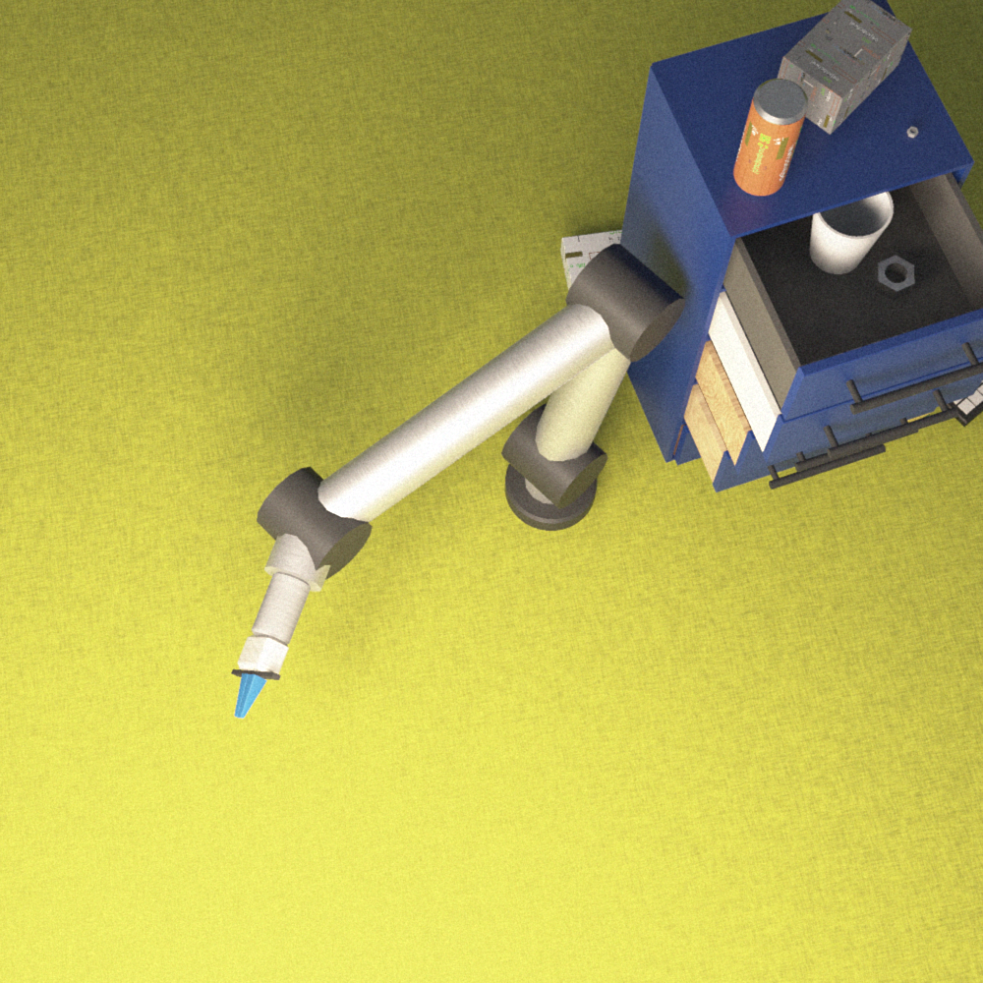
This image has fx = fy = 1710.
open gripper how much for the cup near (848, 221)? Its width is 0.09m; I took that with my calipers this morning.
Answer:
0.09m
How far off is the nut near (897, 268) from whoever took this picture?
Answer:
about 2.01m
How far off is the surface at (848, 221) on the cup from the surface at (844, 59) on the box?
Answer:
about 0.2m
